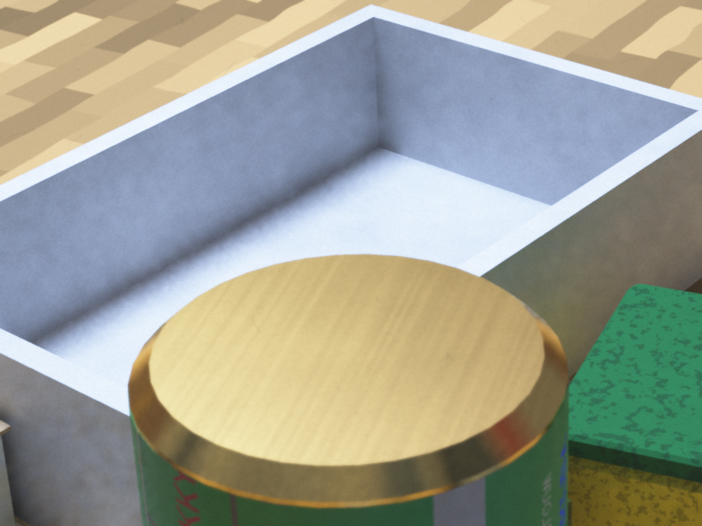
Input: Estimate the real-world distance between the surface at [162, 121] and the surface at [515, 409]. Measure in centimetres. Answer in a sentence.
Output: The 3D distance between the surface at [162, 121] and the surface at [515, 409] comes to 26.3 cm.
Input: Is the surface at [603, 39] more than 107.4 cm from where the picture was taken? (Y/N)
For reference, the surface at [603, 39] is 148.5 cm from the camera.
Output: Y
